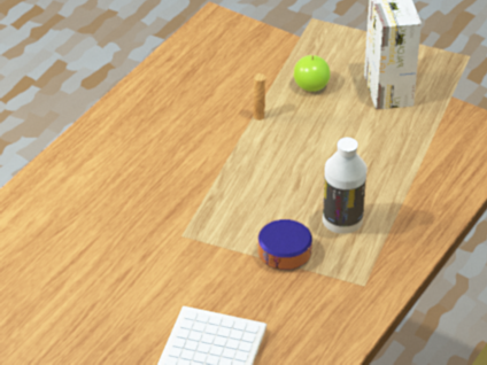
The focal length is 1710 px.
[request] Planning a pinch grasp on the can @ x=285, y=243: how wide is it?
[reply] 0.08 m.
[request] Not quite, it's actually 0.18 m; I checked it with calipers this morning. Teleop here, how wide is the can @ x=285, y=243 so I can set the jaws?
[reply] 0.18 m.
